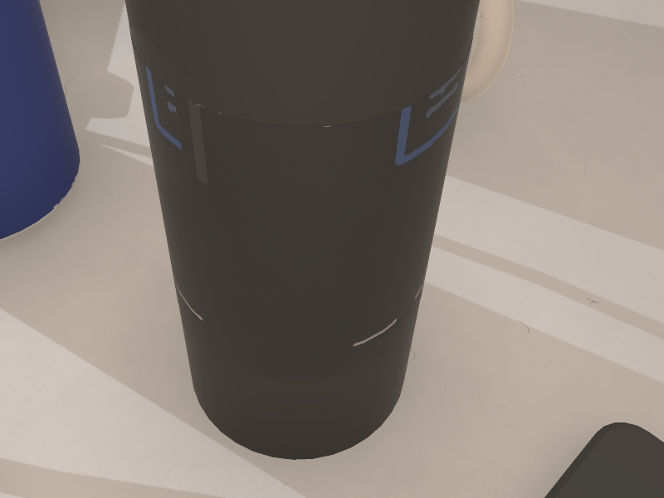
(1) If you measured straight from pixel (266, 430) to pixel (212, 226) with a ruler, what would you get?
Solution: 2.9 inches
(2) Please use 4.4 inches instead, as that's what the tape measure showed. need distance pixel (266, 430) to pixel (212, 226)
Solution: 4.4 inches
